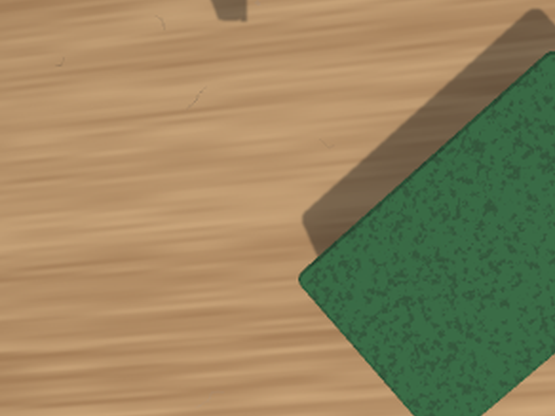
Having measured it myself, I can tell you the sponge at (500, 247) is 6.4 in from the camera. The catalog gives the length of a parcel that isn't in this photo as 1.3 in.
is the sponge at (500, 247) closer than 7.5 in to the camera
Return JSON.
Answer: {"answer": true}
